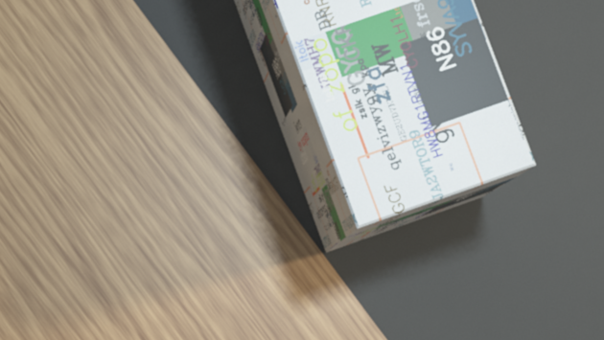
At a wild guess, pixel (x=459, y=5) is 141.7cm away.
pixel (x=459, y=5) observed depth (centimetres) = 67.1
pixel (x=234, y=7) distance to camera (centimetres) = 76.3
